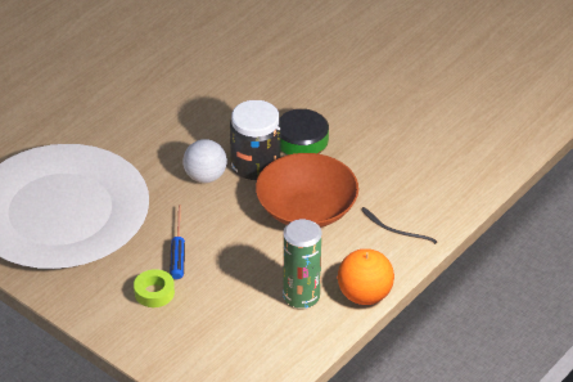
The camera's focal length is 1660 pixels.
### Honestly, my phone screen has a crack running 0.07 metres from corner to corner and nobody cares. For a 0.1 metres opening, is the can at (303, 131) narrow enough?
Yes

